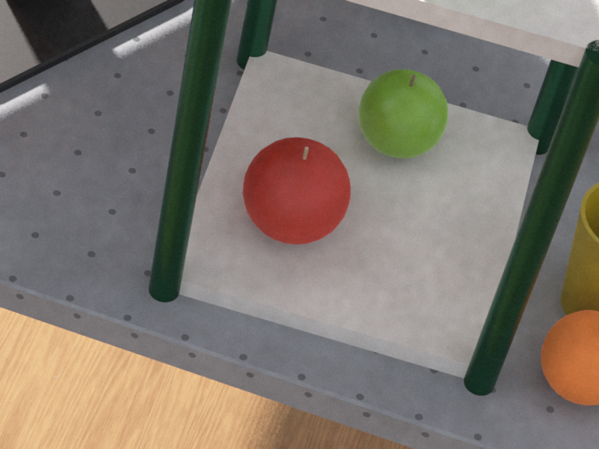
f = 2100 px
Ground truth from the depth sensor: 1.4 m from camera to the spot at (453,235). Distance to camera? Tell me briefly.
From what you told me, 1.4 m.
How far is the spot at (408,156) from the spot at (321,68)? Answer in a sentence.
I get 0.11 m.
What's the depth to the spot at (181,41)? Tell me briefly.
Depth: 1.5 m.
